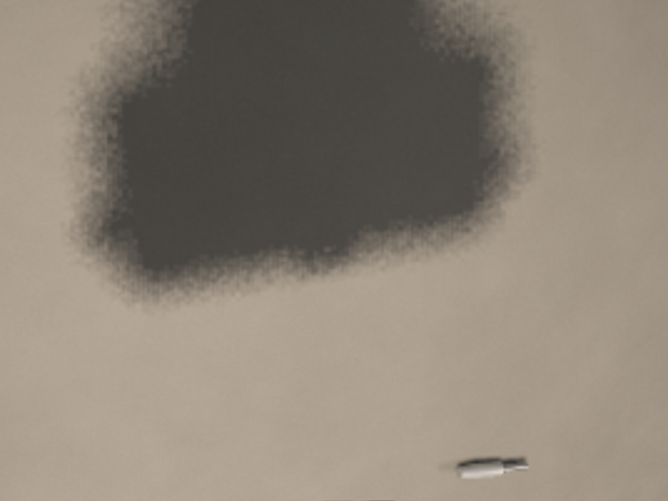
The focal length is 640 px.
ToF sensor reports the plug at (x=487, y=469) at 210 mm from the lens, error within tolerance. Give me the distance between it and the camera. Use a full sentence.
The plug at (x=487, y=469) sits 210 mm from the camera.
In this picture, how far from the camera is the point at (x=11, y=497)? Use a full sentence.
Measured from the camera, the point at (x=11, y=497) is 153 mm away.
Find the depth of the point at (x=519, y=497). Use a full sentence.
The distance from the camera to the point at (x=519, y=497) is 232 mm.
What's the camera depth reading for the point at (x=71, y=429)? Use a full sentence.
Relative to the camera, the point at (x=71, y=429) sits at a depth of 153 mm.
